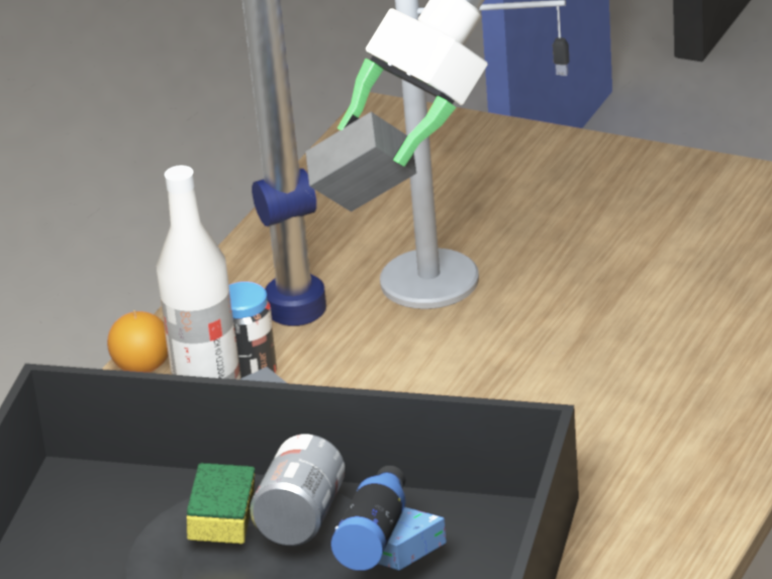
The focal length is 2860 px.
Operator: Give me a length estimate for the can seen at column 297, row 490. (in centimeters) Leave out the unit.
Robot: 12
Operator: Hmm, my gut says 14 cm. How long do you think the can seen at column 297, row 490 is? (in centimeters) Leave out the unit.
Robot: 12
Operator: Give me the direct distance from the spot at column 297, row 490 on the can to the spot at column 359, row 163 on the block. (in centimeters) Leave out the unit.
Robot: 34
